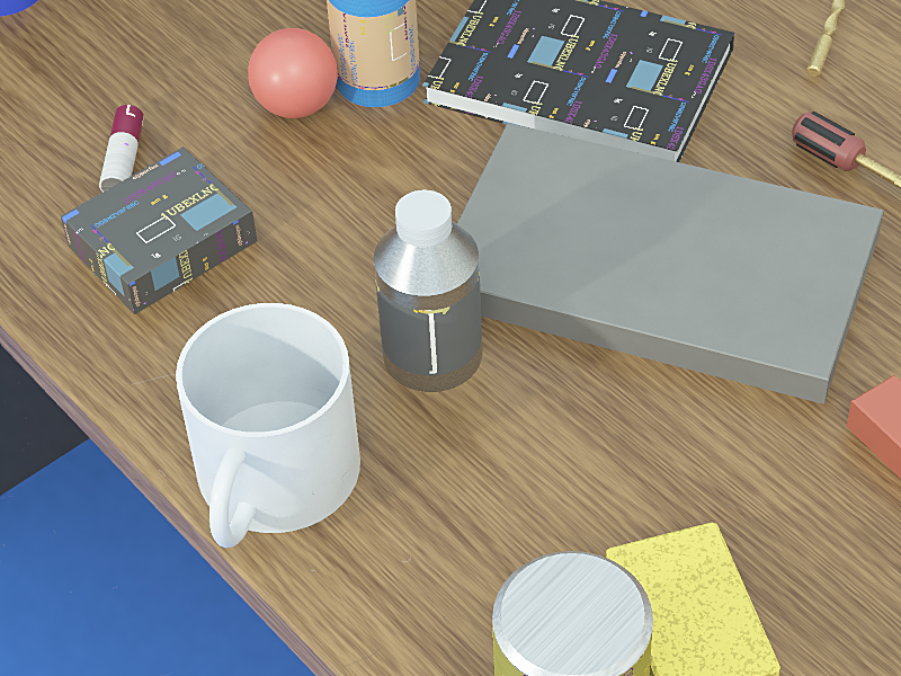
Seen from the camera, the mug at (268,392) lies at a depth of 116.5 centimeters.
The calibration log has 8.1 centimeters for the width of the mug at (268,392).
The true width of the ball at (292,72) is 5 centimeters.
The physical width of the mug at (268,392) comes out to 8.1 centimeters.
